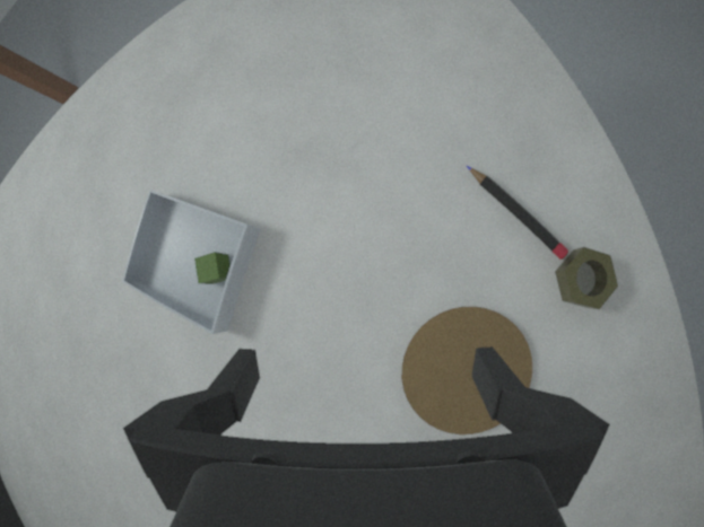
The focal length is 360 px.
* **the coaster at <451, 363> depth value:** 9.3 inches
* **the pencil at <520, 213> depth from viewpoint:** 9 inches
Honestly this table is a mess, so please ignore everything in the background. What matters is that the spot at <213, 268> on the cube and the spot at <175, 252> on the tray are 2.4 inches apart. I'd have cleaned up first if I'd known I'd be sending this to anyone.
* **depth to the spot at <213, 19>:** 12.2 inches
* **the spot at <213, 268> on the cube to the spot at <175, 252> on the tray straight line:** 2.4 inches
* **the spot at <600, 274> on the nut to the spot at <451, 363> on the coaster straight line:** 4.9 inches
